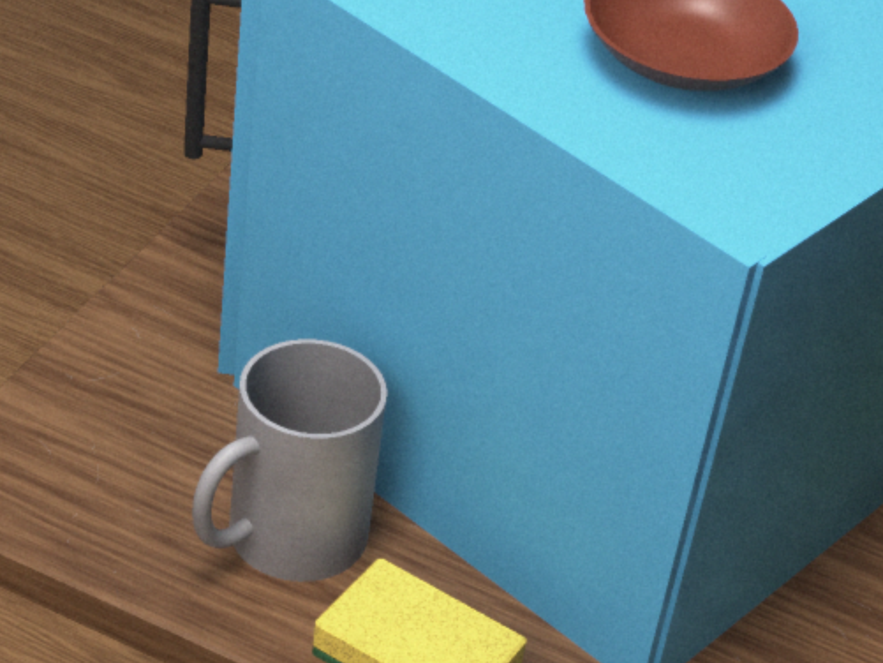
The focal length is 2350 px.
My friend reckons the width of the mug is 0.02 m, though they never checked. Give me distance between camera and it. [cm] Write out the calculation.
True size ≈ 8.3 cm
Opposite edges: (223, 449), (377, 469)
Size in the image = √((377 − 223)² + (469 − 449)²) = 155 px
Distance = focal length × true size ÷ size in the image = 2350 × 8.3 ÷ 155 = 125.8 cm
